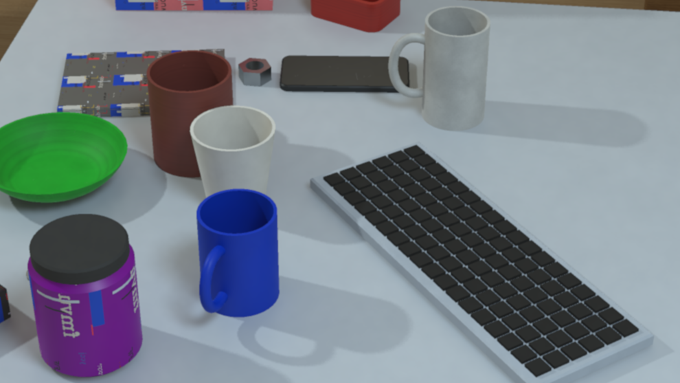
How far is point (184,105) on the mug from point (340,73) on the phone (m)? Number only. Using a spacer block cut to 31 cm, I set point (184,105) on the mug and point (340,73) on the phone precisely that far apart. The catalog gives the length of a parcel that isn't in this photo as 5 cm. 0.31
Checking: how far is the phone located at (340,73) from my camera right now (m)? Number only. 1.97
